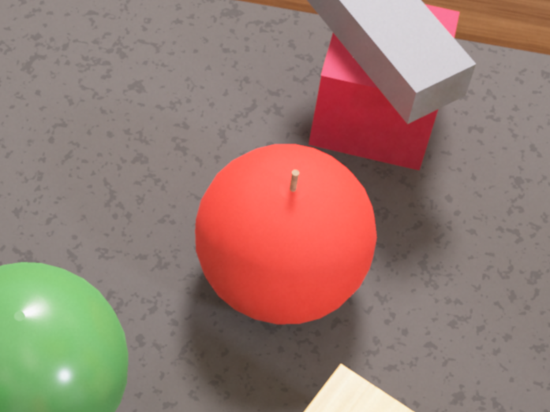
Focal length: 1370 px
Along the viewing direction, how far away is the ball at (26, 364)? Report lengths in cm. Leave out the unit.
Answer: 43
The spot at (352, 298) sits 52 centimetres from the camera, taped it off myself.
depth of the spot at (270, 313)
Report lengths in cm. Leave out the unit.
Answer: 48
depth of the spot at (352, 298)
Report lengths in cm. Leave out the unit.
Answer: 52
